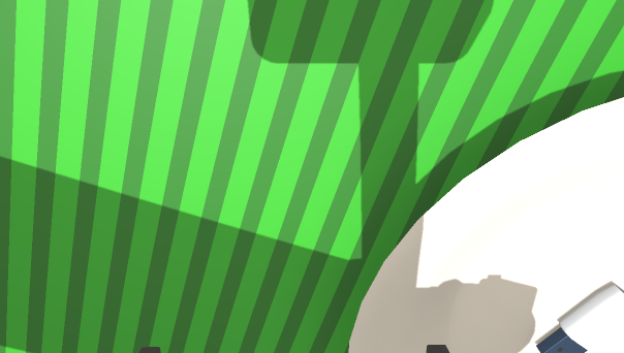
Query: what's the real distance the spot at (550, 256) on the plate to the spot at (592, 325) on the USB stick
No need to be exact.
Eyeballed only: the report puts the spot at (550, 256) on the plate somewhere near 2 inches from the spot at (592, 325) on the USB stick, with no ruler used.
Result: roughly 1 inch
